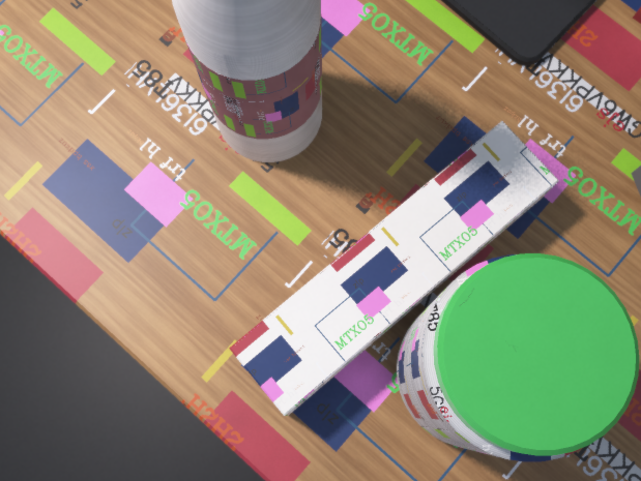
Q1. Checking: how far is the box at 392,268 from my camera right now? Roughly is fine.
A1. 40 cm

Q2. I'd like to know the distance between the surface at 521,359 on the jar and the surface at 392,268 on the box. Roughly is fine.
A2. 12 cm

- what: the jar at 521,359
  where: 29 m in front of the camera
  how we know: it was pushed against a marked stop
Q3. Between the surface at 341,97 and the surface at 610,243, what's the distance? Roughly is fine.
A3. 17 cm

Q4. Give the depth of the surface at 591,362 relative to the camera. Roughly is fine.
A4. 29 cm

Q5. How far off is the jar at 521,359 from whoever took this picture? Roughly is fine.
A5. It looks closer to 29 cm, so I'd double-check that 29 m.

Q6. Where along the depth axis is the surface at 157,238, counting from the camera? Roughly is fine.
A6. 45 cm

